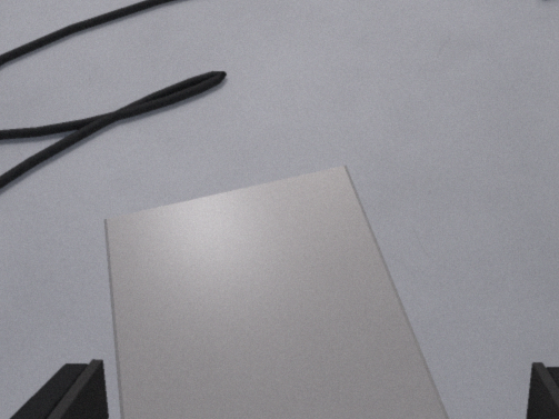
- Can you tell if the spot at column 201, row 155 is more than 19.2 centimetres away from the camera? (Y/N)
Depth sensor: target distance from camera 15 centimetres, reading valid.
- N
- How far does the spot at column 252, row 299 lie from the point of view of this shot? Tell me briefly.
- 8.5 centimetres from the camera.
